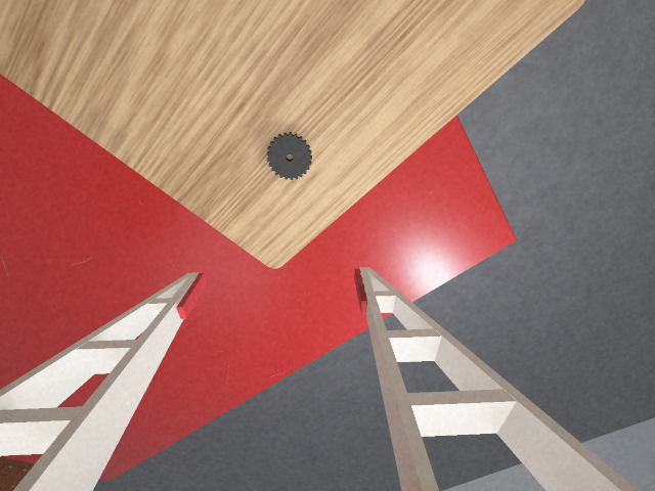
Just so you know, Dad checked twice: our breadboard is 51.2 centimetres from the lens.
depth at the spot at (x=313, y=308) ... 42.4 centimetres
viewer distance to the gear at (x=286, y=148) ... 28.3 centimetres
